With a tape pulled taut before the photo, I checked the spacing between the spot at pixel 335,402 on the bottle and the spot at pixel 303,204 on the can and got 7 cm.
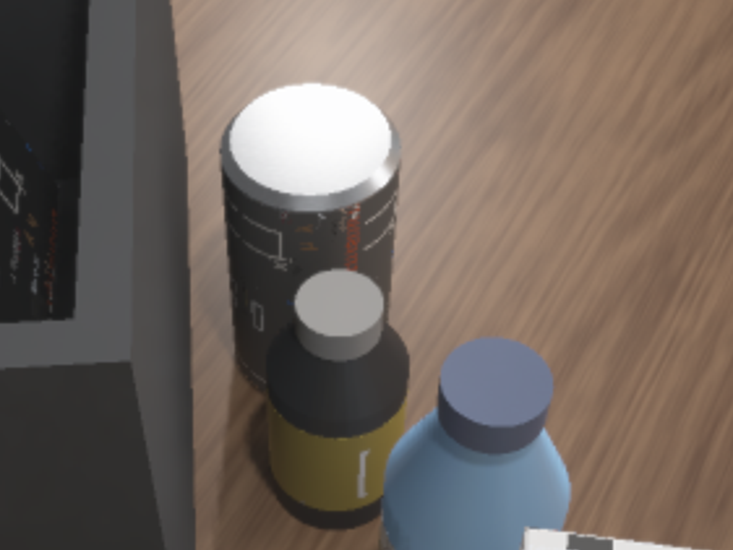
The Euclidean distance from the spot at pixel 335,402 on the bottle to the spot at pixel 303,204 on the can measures 7 cm.
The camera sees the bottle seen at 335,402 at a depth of 44.6 cm.
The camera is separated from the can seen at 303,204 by 45.5 cm.
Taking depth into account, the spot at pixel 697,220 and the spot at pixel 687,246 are 1.8 cm apart.
